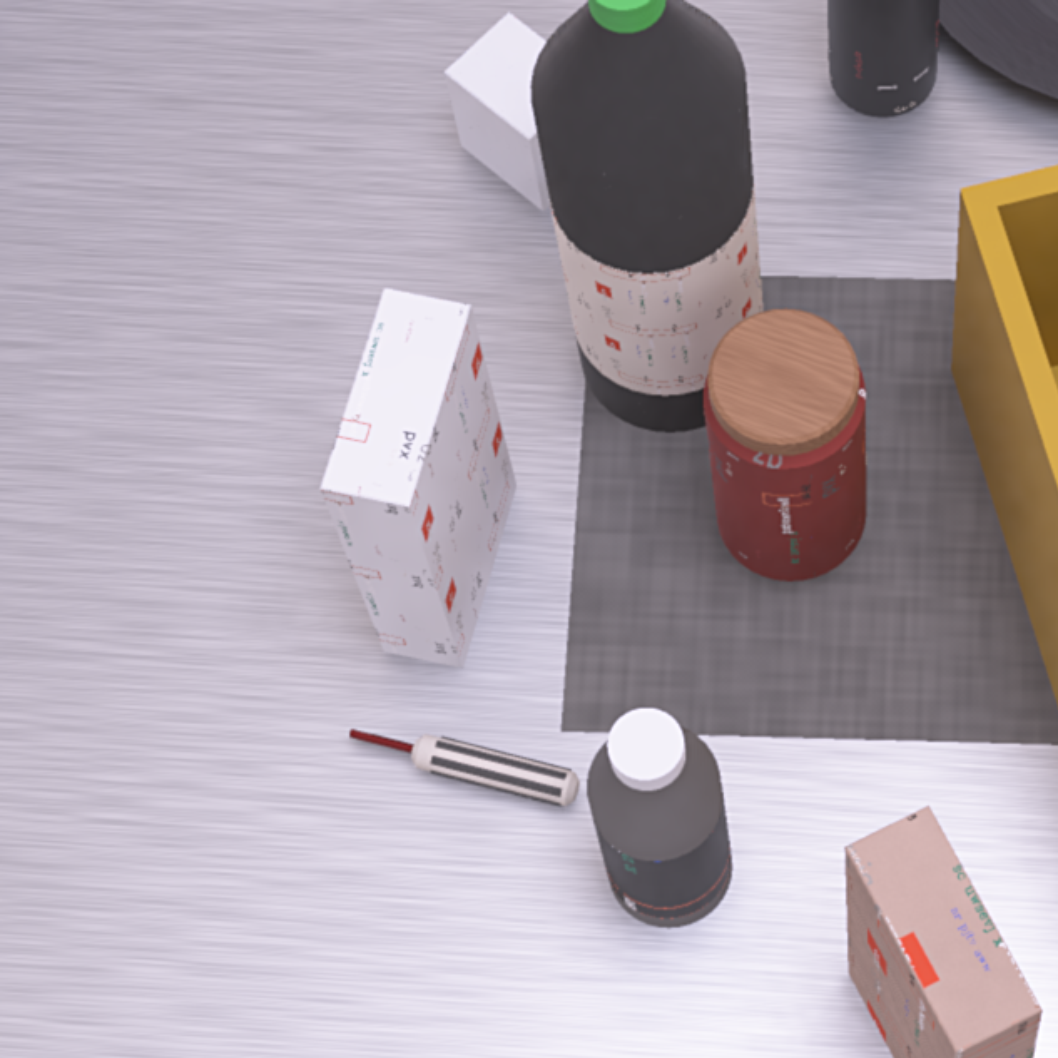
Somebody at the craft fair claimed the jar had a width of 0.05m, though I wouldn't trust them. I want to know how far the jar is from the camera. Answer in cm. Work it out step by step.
True span ≈ 6.6 cm
Endpoints: (709, 445), (864, 445)
Span in the image = 864 - 709 = 155 px
Focal length ≈ 3140 px
Depth = focal length * true span / span in the image = 3140 * 6.6 / 155 = 133.7 cm
